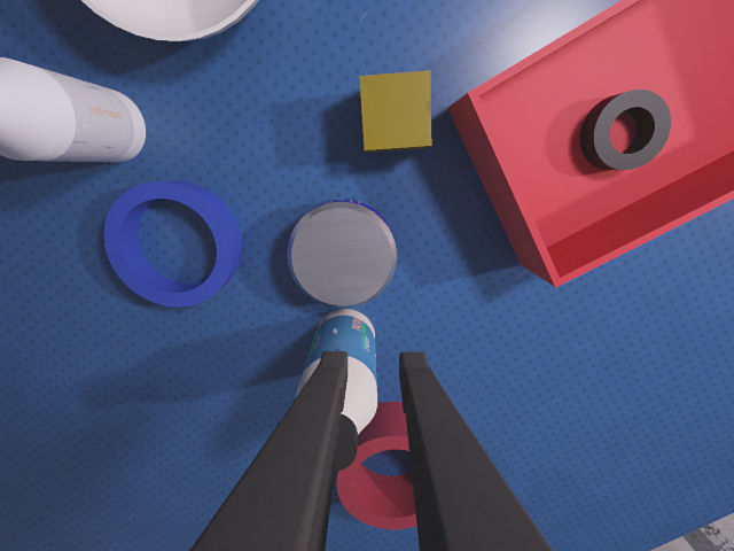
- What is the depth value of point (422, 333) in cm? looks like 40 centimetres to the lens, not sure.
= 33.8
